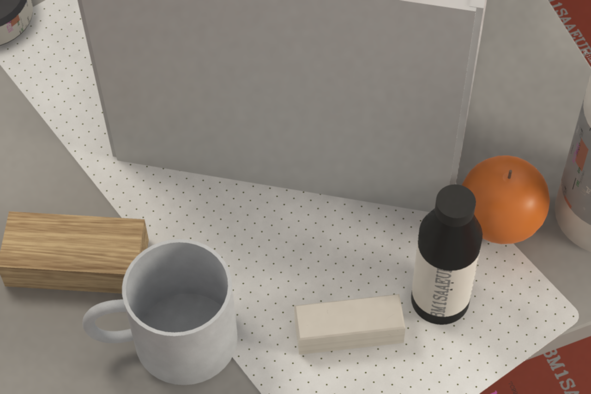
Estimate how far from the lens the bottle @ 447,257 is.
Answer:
About 1069 mm
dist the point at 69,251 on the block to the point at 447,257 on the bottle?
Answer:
About 322 mm
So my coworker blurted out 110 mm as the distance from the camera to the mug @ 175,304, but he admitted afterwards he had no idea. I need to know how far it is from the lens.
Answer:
About 1173 mm
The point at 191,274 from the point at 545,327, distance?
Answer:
About 300 mm
